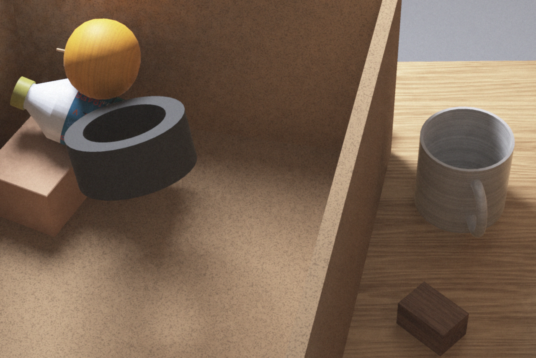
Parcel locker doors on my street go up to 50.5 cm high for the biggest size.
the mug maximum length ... 12.2 cm.
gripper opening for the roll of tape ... 10.8 cm.
